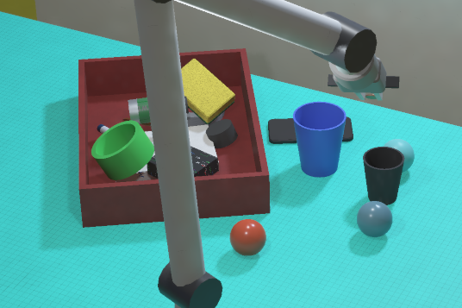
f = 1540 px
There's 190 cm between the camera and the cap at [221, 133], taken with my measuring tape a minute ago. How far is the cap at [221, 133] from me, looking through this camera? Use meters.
1.9
